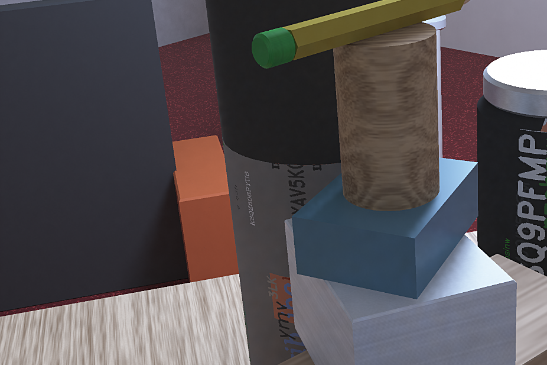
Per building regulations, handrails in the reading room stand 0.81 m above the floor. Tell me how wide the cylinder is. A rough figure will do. around 0.03 m
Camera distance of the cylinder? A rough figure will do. around 0.26 m
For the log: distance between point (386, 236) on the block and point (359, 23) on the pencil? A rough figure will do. around 0.06 m
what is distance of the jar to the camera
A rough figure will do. around 0.43 m
